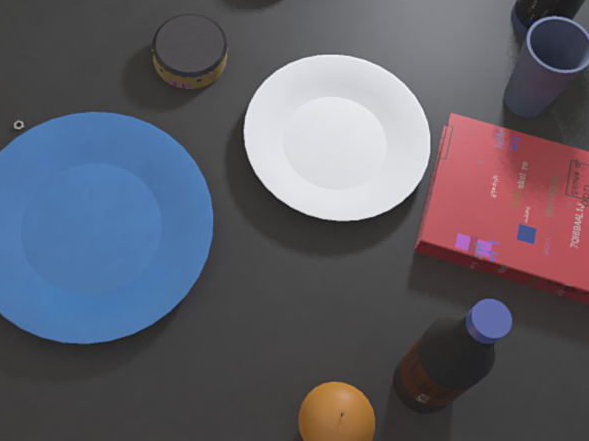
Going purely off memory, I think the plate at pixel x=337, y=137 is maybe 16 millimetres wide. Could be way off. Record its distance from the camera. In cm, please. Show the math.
Actual size ≈ 20.1 cm
Edge pixels: (245, 138), (429, 138)
Size in pixels = 429 − 245 = 184 px
Focal length ≈ 900 px
Depth = focal length × actual size ÷ size in pixels = 900 × 20.1 ÷ 184 = 98.3 cm
